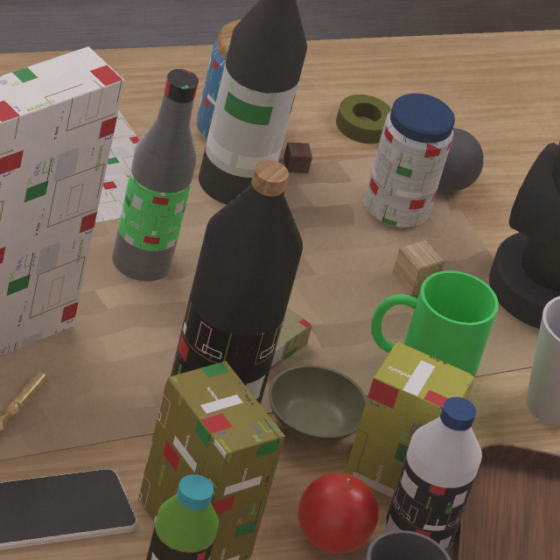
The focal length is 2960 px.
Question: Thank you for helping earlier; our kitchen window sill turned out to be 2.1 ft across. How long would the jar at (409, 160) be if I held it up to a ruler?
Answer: 0.5 ft.

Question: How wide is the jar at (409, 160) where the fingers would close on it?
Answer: 0.2 ft.

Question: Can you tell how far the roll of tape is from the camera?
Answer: 10.3 ft.

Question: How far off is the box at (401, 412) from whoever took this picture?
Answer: 8.8 ft.

